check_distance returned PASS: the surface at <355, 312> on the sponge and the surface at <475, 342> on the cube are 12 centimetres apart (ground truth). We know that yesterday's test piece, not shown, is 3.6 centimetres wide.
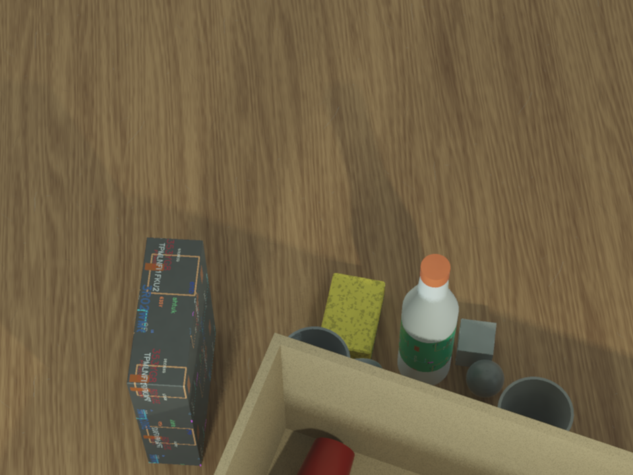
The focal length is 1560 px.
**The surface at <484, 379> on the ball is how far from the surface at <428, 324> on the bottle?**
11 centimetres.

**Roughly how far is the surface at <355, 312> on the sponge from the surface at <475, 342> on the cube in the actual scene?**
12 centimetres.

